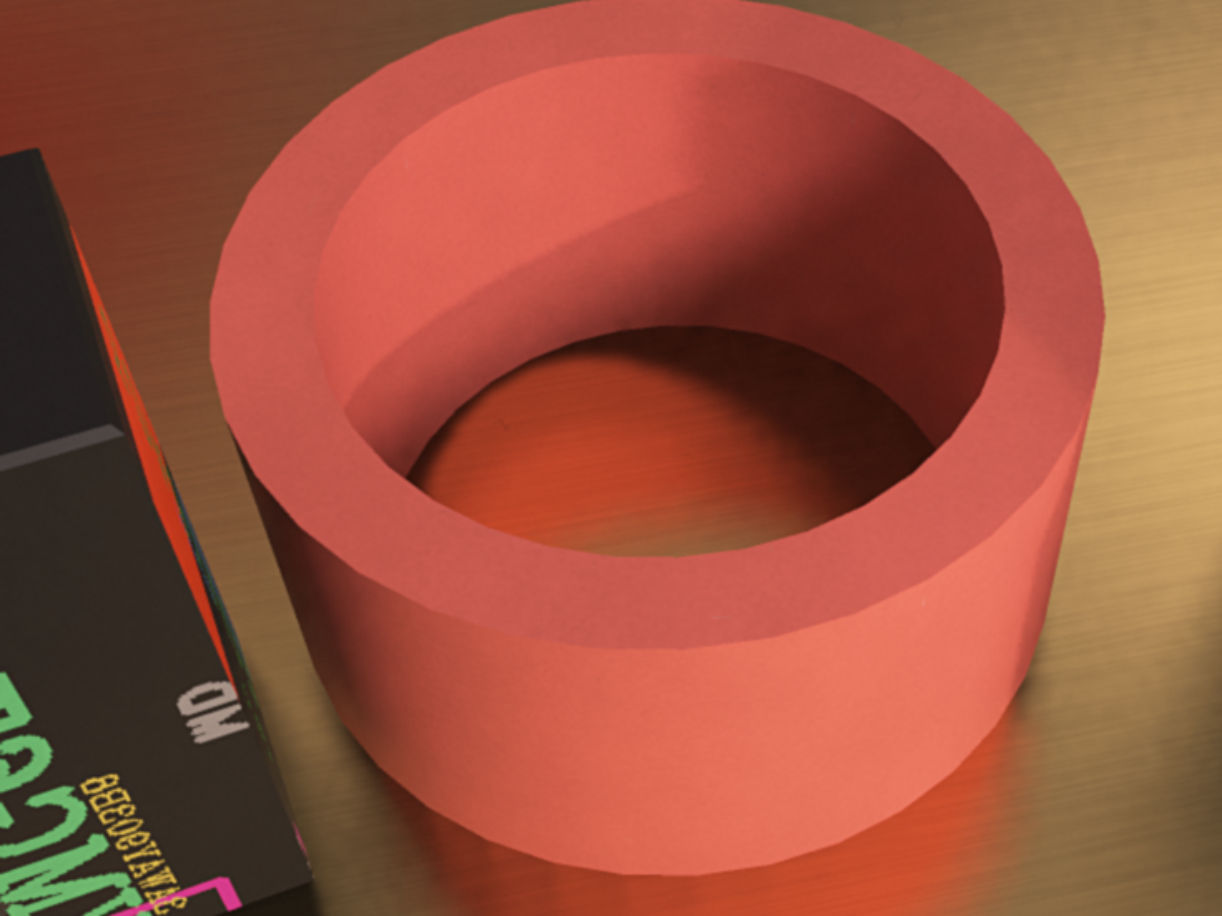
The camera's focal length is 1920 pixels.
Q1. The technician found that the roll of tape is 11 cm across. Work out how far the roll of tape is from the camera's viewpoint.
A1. 29.5 cm from the camera.

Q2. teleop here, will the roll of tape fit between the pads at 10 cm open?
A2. No.

